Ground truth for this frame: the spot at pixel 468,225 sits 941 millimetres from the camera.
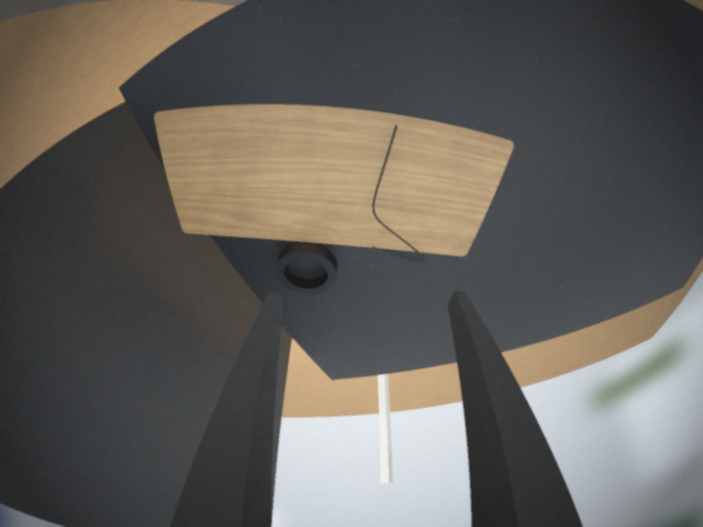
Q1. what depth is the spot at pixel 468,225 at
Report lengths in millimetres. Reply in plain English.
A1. According to the information above, 941 millimetres.

